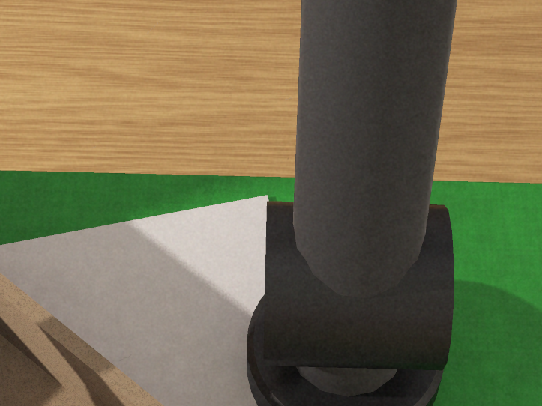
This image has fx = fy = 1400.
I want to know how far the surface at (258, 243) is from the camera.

Estimated at 35.2 in.

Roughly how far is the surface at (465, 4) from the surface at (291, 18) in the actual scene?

Around 8.8 in, point to point.

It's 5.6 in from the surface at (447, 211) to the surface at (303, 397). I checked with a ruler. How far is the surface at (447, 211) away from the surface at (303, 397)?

That's given as 5.6 in.

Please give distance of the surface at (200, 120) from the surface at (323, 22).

Straight line: 43 in.

